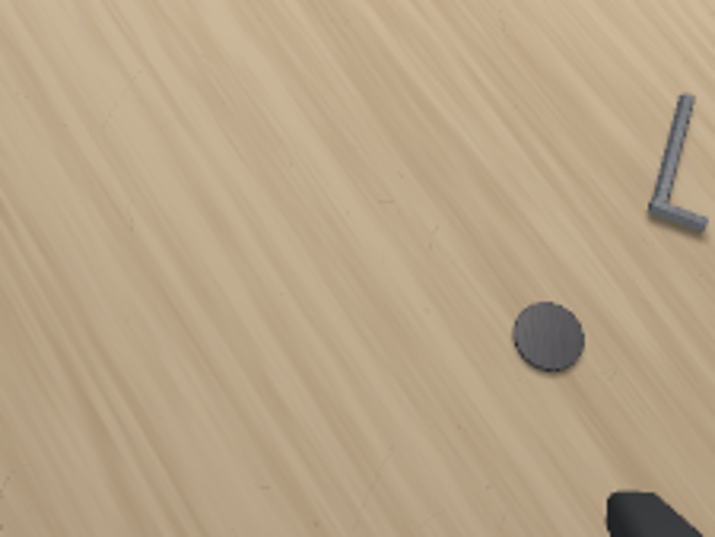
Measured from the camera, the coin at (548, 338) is 39.4 centimetres away.
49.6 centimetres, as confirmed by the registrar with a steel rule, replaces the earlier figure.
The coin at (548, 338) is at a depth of 49.6 centimetres.
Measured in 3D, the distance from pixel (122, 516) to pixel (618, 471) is 19.3 centimetres.
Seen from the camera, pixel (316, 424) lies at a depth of 47.2 centimetres.
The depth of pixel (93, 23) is 52.9 centimetres.
